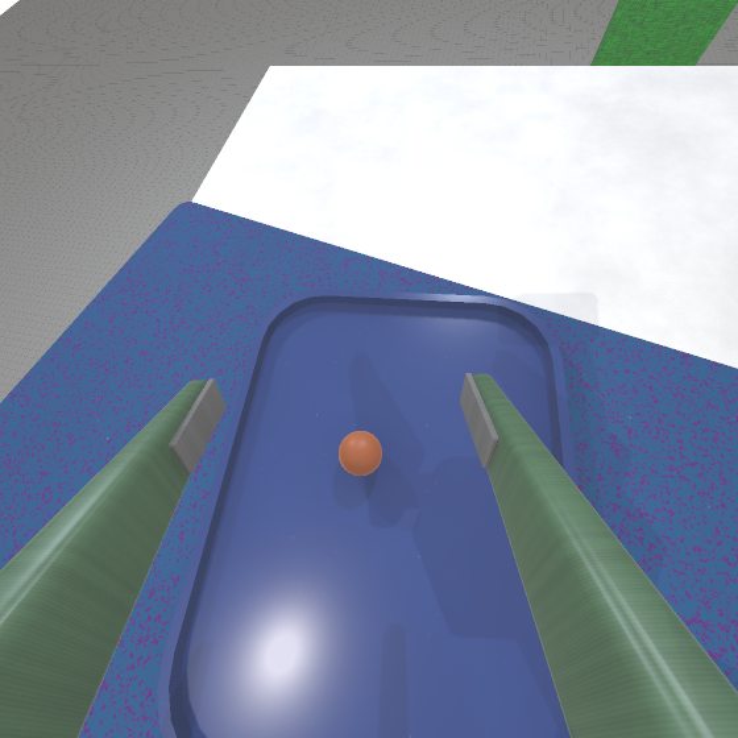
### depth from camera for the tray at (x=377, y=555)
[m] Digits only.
0.174

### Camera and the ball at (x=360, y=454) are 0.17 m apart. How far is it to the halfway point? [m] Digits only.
0.085

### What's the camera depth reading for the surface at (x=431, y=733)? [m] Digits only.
0.144

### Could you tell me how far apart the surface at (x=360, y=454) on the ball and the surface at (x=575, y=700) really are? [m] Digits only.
0.124

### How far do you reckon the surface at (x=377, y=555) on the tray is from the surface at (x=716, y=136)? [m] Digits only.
0.441

